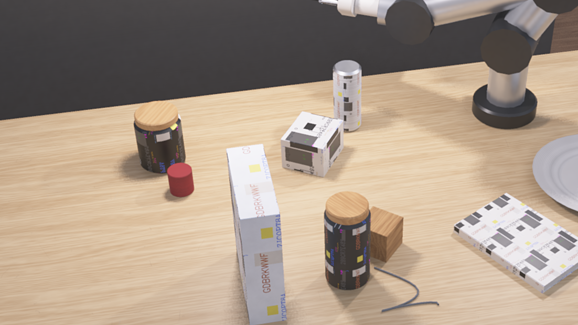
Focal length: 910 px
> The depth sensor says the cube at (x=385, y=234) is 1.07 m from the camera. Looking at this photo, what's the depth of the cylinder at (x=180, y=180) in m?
1.19 m.
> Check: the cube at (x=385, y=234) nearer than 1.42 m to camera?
Yes.
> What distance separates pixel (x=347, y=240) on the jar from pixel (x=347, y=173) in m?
0.24 m.
